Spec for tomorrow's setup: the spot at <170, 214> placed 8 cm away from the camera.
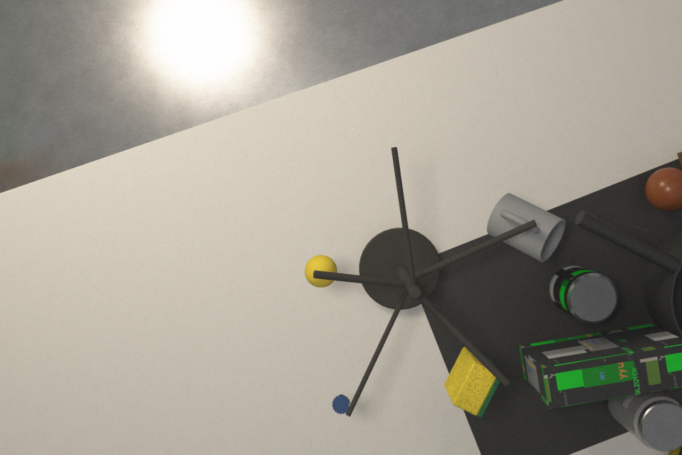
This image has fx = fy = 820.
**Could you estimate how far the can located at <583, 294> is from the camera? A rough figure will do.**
Around 118 cm.

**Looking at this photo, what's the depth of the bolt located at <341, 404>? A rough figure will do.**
Around 108 cm.

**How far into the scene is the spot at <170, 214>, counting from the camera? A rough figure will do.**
Around 128 cm.

